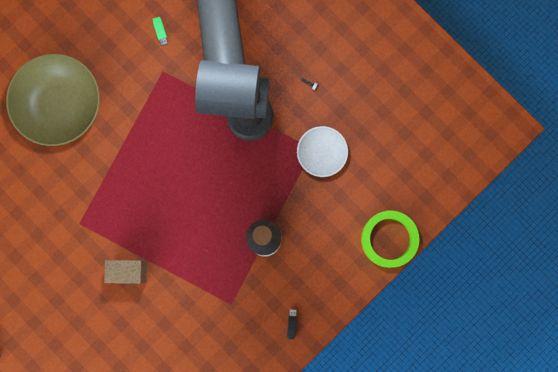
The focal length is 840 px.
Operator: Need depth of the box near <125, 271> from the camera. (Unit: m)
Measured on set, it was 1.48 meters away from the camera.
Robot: 1.48
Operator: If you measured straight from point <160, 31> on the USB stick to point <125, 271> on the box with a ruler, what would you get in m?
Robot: 0.46
